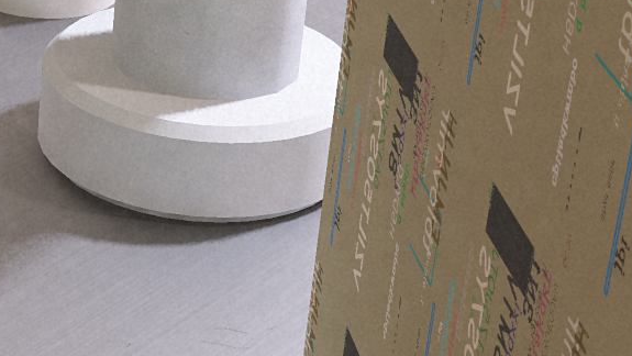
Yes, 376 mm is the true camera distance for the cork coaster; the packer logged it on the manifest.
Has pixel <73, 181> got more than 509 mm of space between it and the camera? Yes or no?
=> Yes
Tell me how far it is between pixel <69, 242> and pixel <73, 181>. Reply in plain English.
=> roughly 38 mm
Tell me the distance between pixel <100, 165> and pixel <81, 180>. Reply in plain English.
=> About 11 mm, straight-line.
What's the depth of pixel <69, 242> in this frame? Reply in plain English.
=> 681 mm or so.
